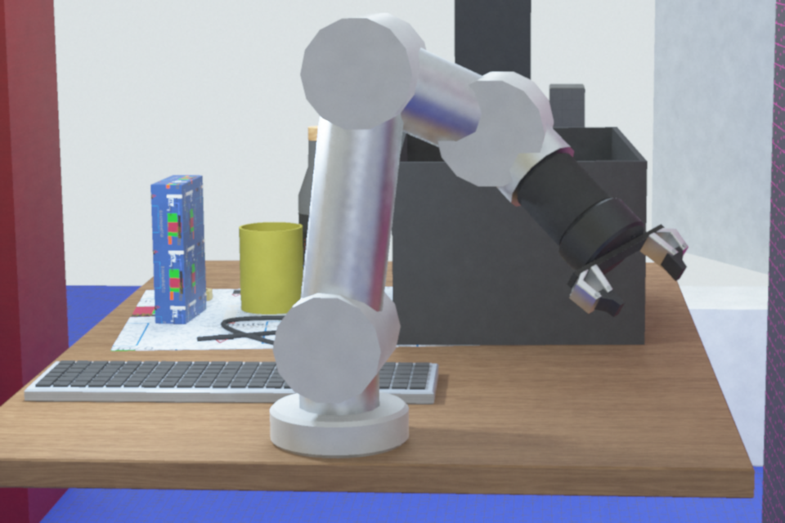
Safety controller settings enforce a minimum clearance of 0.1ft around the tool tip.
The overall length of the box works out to 0.6ft.
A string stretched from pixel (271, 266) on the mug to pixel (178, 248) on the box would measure 0.4ft.
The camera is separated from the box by 7.3ft.
